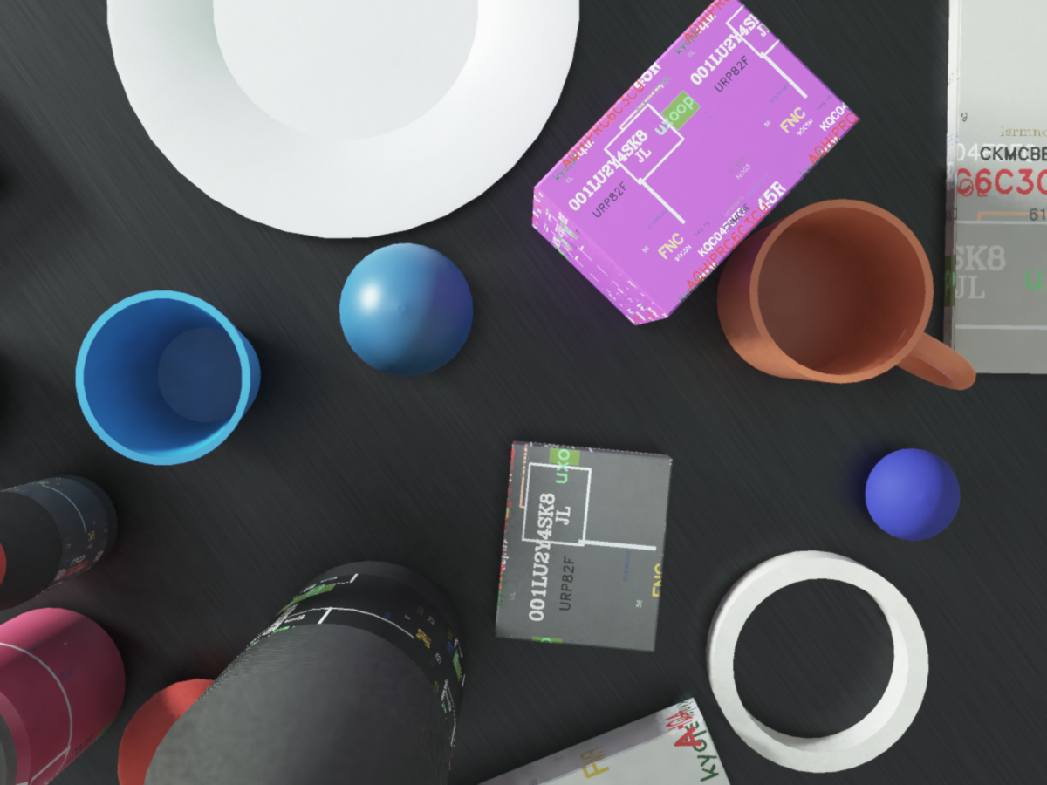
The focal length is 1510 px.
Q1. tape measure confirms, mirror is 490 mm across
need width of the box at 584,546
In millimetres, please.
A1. It measures about 69 mm.

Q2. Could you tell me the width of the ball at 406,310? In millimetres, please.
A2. Probably around 55 mm.

